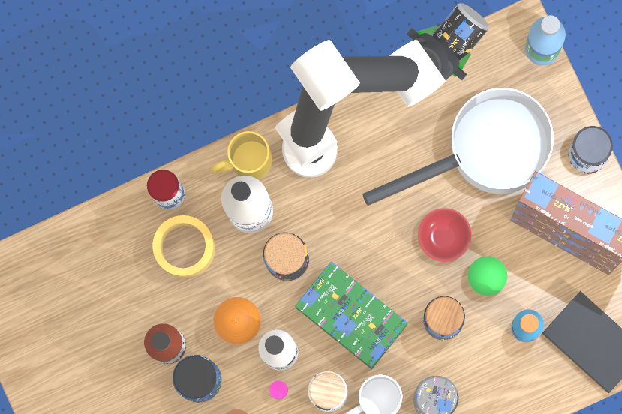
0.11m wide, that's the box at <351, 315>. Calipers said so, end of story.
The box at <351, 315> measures 0.11m across.
